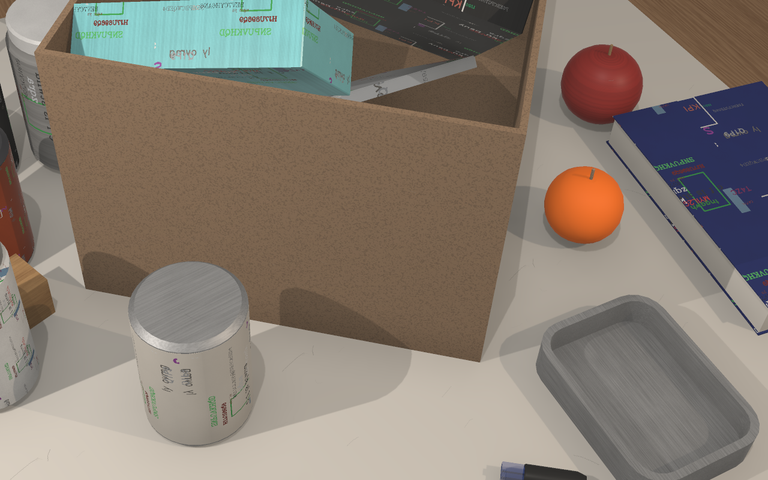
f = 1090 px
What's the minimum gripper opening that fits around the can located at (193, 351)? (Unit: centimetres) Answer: 7.1 cm.
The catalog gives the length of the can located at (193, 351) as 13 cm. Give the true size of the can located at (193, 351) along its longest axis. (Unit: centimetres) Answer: 13 cm.
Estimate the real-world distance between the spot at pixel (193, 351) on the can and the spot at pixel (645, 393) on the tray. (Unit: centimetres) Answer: 34.1 cm.
